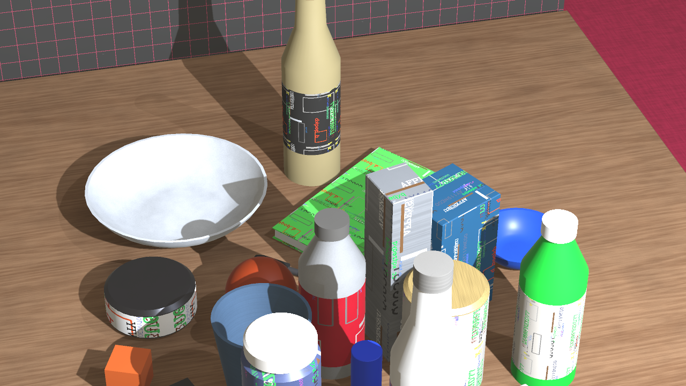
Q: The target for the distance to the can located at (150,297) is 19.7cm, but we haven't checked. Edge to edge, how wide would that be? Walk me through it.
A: Distance ≈ 137.6 cm
Endpoints: (105, 301), (196, 293)
Span in the image = sqrt((196 - 105)^2 + (301 - 293)^2) = 91 px
Focal length ≈ 1490 px
Actual span = distance * span in the image / focal length = 137.6 * 91 / 1490 = 8.4 cm
